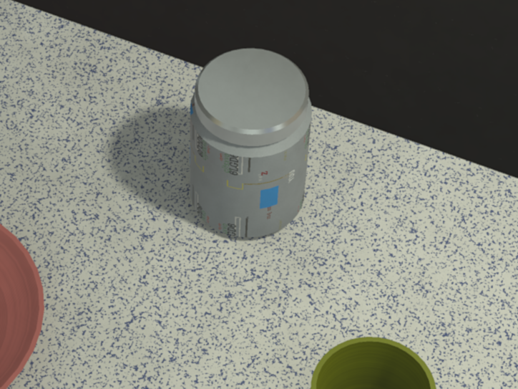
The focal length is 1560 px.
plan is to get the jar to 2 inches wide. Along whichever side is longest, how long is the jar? 4.8 inches.
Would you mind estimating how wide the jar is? 2.9 inches.
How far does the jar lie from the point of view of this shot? 36.6 inches.
